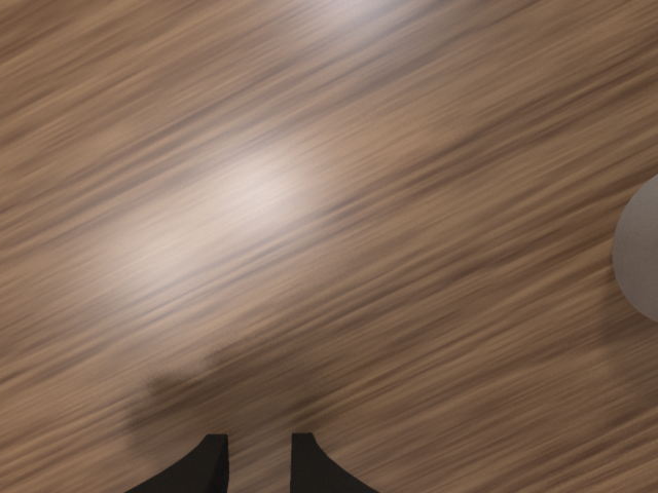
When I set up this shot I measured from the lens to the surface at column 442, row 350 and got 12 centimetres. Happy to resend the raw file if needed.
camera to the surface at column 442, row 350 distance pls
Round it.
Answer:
The depth is 12 centimetres.
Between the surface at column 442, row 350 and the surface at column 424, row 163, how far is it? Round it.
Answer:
4 centimetres
